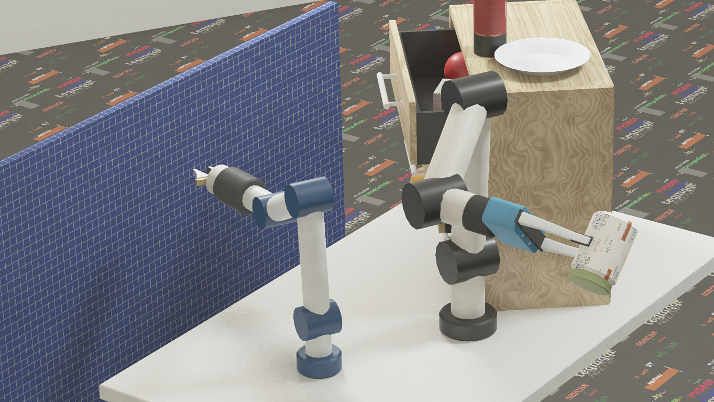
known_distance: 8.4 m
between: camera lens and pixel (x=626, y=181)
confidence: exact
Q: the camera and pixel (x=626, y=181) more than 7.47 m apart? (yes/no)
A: Yes.
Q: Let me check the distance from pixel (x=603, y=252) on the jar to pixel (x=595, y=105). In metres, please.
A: About 0.59 m.
